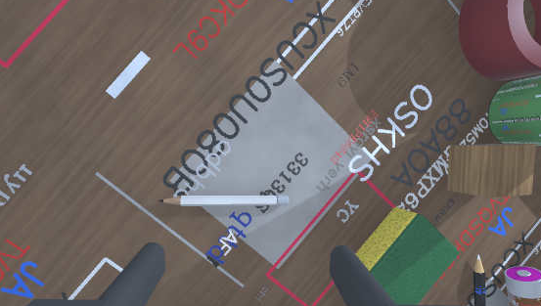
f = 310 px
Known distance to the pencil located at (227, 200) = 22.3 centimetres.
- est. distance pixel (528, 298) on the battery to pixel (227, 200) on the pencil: 28 centimetres
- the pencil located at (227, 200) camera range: 22.3 centimetres
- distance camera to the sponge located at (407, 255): 23.4 centimetres
